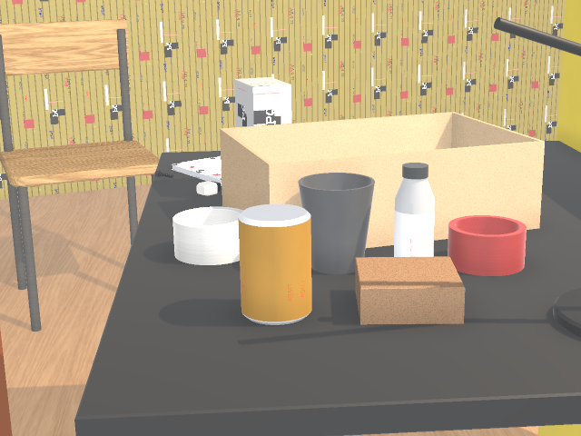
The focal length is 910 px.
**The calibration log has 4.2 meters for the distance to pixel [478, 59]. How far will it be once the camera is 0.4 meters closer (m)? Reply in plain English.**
That comes to 3.8 meters.

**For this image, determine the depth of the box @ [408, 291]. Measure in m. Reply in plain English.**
0.791 meters.

